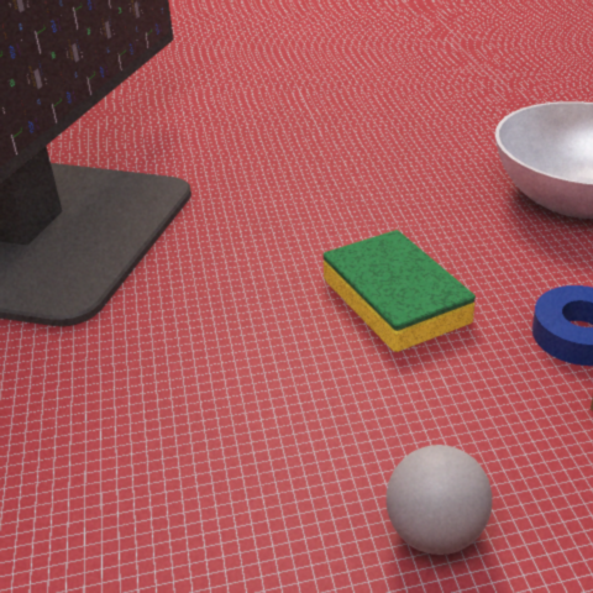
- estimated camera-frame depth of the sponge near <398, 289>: 60.9 centimetres.
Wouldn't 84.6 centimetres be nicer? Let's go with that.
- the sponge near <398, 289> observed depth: 60.9 centimetres.
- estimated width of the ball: 5.4 centimetres.
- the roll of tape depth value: 61.9 centimetres.
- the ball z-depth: 42.2 centimetres.
